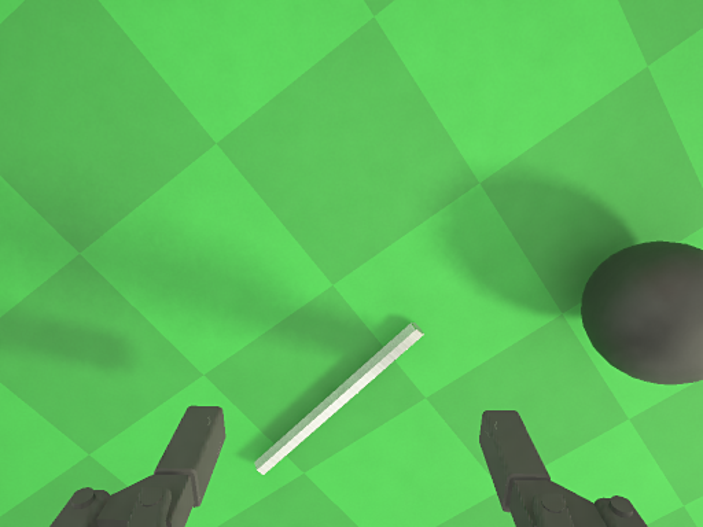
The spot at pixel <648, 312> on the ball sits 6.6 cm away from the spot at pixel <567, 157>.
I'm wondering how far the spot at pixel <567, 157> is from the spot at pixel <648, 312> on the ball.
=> 6.6 cm
